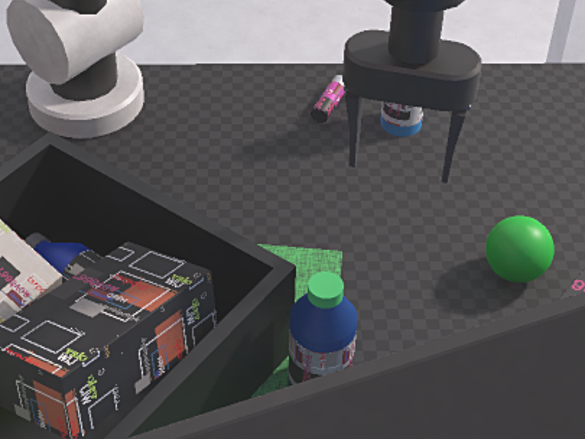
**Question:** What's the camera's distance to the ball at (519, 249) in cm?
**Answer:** 107.6cm

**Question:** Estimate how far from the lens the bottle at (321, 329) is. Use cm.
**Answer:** 93.8cm

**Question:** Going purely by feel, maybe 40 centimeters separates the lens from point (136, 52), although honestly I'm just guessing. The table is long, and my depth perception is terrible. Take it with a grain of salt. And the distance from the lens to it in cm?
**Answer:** 247.5cm

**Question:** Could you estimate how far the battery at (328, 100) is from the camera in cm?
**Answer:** 128.9cm

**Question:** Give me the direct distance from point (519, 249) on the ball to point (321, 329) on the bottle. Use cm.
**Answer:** 24.8cm

